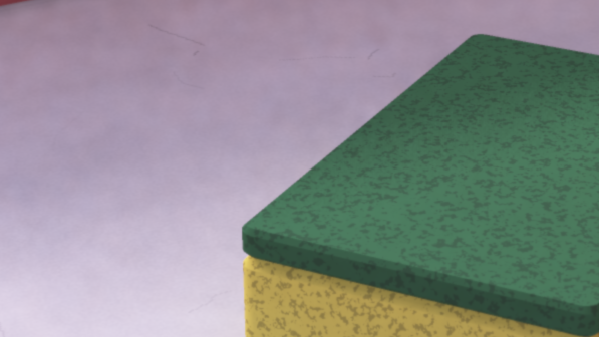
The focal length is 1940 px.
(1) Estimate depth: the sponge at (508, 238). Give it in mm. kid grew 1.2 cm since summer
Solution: It's 346 millimetres away.
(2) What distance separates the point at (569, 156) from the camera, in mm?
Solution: About 376 millimetres.
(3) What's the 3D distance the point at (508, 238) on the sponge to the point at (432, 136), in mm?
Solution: 45 millimetres or so.
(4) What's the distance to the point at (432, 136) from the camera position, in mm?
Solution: Depth: 386 millimetres.
